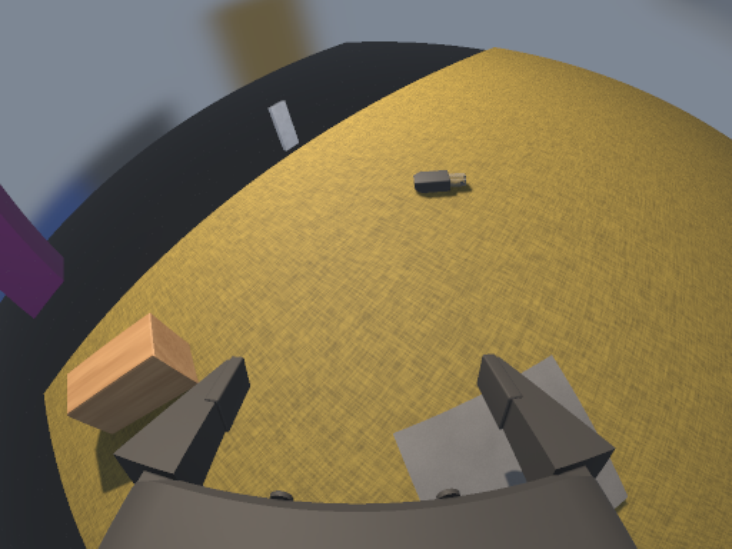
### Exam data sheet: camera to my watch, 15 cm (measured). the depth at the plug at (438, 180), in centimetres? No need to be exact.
26

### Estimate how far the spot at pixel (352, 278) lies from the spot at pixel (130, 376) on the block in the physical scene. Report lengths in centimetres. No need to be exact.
17

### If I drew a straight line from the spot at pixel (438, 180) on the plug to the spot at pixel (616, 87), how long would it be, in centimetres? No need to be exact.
58

